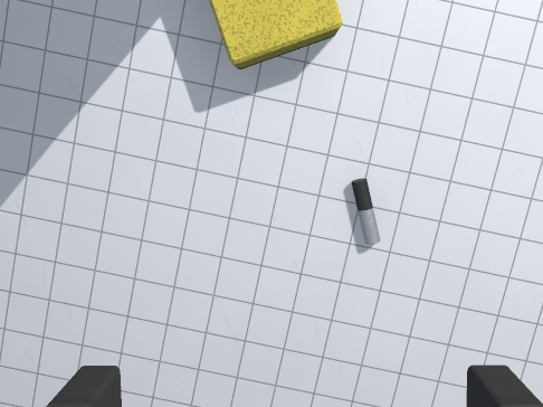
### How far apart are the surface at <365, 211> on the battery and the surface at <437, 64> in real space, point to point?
about 4.3 inches

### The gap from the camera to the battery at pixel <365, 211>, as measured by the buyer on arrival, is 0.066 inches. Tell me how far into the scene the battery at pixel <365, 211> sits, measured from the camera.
That 0.066 inches doesn't fit this picture. I'd estimate 13 inches.

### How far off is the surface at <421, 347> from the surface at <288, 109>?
about 7.6 inches

